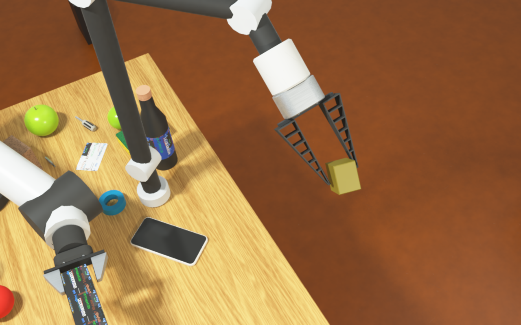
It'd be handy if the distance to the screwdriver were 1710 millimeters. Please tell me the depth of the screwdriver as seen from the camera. ~1409 millimeters
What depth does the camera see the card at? ~1361 millimeters
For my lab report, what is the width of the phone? ~74 millimeters
